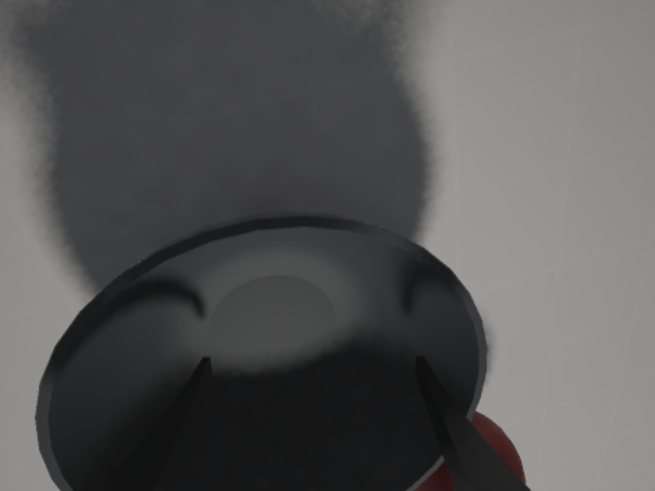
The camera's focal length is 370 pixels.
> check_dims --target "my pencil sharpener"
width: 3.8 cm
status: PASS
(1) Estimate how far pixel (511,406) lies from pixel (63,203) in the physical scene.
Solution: 25 cm
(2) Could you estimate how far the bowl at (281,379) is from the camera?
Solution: 17.3 cm
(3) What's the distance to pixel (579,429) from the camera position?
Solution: 25.5 cm
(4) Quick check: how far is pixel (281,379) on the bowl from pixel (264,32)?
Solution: 14.1 cm
